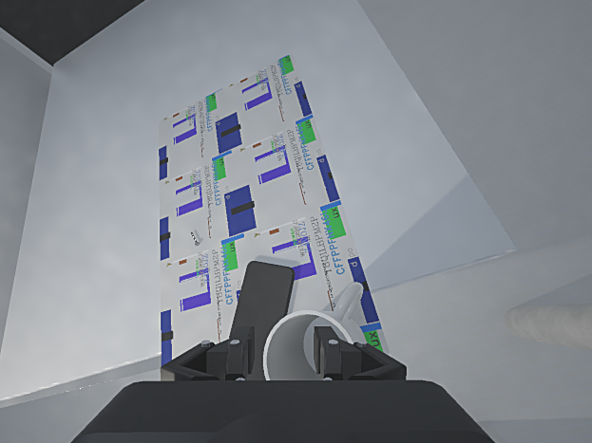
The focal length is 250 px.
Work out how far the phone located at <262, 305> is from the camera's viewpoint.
317mm
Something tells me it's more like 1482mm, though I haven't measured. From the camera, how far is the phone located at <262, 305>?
317mm
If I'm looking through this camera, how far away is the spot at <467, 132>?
984mm
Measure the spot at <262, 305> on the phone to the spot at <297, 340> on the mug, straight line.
68mm
